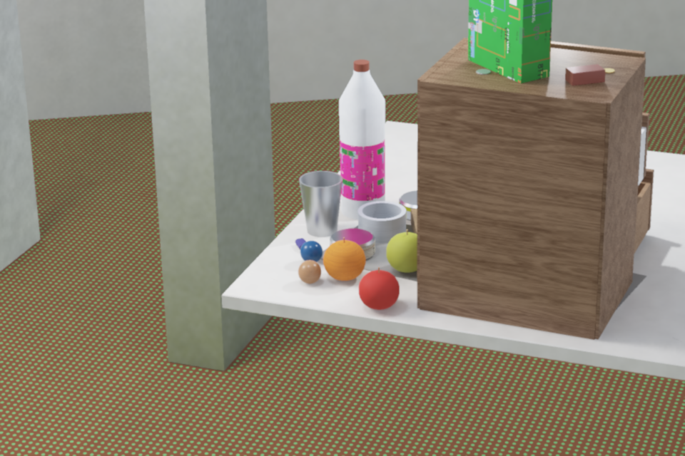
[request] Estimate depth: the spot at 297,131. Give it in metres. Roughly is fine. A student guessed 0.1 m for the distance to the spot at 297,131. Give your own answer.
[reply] 6.1 m
